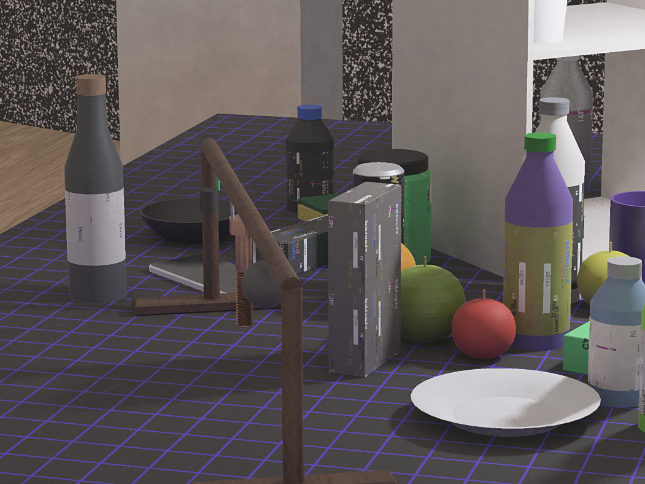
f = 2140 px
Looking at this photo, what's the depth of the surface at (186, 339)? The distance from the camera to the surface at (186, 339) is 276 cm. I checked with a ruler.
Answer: 276 cm.
